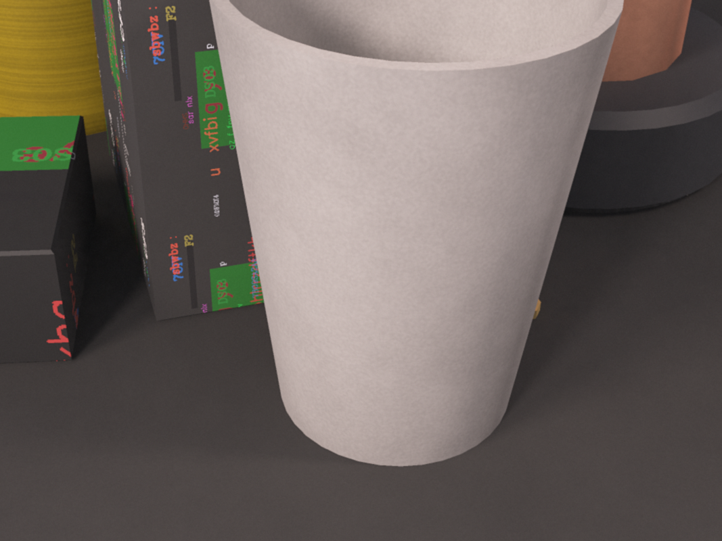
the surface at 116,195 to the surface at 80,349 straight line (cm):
7.4
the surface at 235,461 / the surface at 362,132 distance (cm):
9.6
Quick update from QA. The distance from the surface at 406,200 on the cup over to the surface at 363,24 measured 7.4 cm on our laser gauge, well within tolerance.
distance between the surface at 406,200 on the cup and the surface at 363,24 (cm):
7.4
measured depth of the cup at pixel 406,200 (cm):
22.1
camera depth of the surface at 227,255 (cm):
31.3
